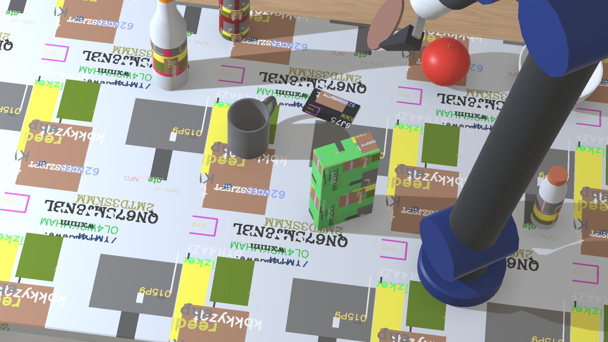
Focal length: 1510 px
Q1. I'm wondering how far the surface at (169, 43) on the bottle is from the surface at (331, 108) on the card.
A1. 0.3 m

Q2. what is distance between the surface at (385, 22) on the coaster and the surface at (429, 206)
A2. 0.3 m

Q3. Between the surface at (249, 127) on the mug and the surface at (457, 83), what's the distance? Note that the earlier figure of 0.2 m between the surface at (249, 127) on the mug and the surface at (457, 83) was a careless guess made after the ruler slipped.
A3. 0.4 m

